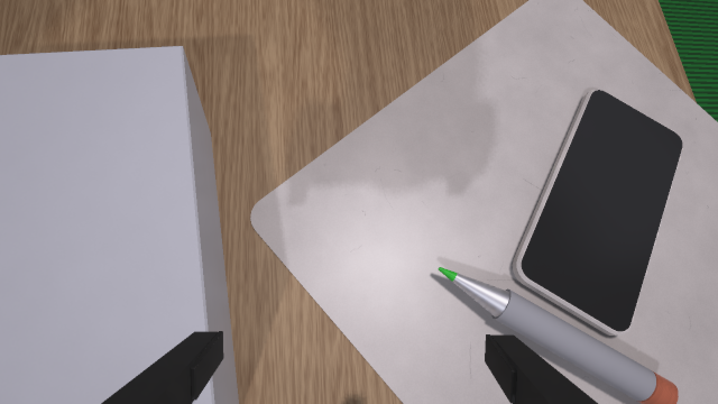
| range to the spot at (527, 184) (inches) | 11 |
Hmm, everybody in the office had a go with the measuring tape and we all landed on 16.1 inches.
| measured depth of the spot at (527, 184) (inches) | 16.1 |
